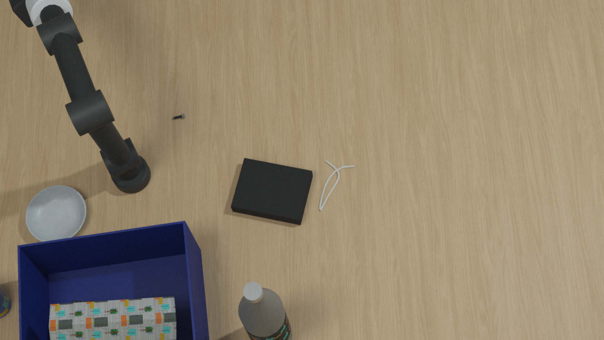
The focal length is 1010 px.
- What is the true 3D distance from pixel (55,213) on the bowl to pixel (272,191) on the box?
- 0.43 m
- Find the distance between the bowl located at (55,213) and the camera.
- 1.99 m
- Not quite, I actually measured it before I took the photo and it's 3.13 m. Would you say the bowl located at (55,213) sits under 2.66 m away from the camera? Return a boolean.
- false
